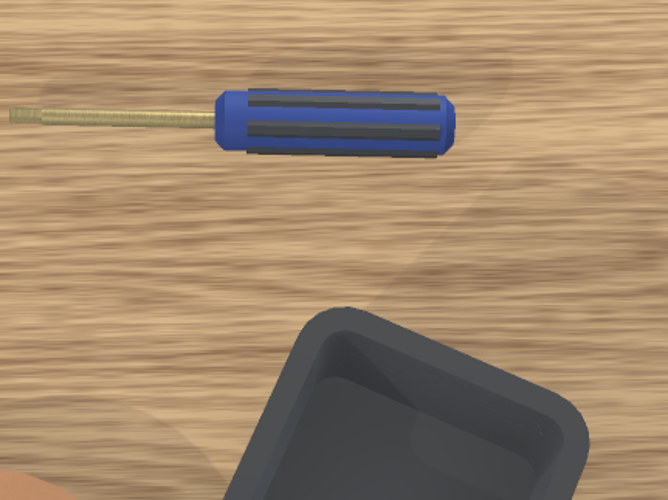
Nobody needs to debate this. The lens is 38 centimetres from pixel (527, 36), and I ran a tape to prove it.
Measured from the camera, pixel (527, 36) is 38 centimetres away.
